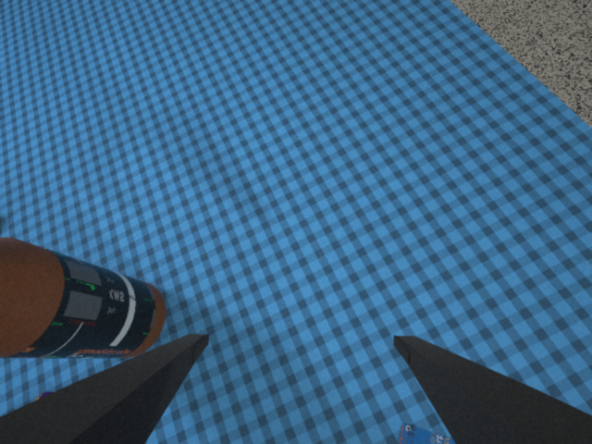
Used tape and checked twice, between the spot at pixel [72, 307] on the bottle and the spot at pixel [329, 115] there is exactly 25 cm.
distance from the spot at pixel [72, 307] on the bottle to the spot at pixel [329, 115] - 25 cm.
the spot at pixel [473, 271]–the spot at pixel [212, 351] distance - 20.1 cm.
